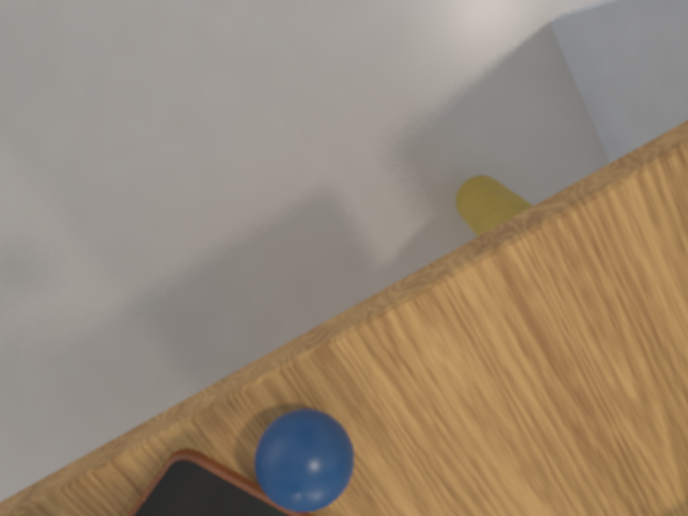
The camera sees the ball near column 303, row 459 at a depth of 24.2 centimetres.
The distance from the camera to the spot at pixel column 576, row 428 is 28.3 centimetres.
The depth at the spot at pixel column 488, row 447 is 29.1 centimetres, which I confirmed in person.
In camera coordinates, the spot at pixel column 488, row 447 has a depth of 29.1 centimetres.
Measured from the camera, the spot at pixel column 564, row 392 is 28.2 centimetres away.
